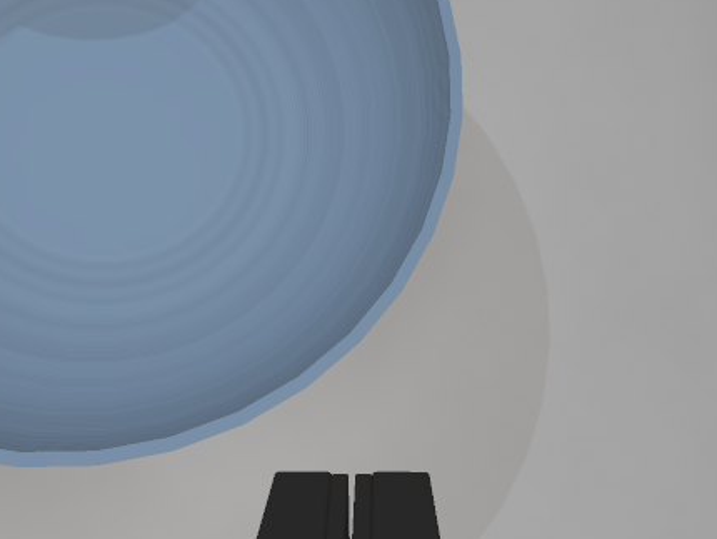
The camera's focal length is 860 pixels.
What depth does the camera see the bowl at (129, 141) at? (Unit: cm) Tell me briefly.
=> Maybe 23.6 cm.
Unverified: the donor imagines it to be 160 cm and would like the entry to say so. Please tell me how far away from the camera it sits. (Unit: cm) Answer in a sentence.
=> Its depth is about 23.6 cm.
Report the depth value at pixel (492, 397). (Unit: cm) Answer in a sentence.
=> It's roughly 24.4 cm from the lens.
